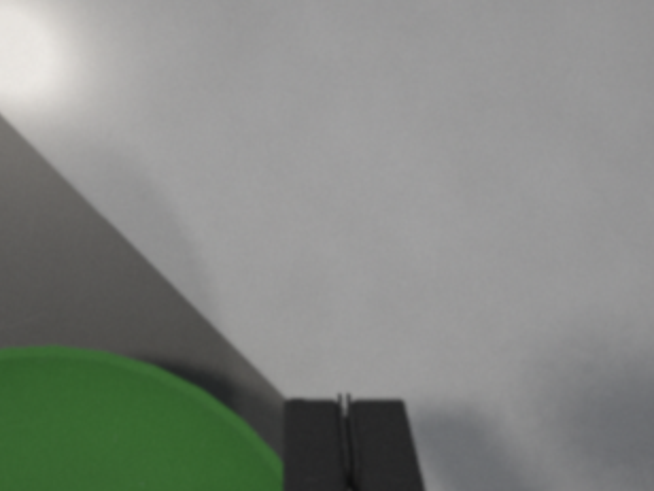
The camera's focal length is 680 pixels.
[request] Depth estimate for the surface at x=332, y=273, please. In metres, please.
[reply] 0.229 m.
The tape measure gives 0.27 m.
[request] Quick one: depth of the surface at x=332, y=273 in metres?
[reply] It's 0.27 m.
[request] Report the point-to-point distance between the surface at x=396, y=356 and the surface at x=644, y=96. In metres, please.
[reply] I get 0.14 m.
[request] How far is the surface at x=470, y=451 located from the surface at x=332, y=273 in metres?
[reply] I get 0.091 m.
